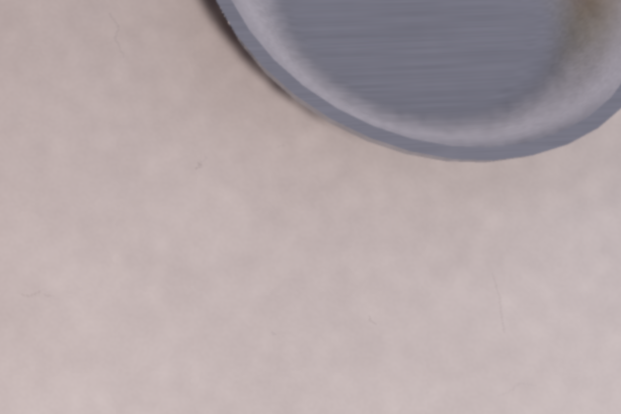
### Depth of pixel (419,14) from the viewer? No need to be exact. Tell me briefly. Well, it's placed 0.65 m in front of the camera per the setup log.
0.65 m.

